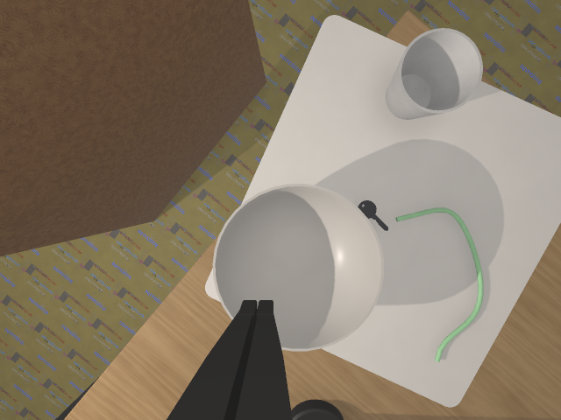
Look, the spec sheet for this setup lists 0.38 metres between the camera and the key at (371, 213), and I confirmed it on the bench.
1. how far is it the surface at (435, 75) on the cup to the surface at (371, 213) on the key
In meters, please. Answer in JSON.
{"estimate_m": 0.191}
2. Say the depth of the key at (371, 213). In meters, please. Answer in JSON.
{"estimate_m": 0.38}
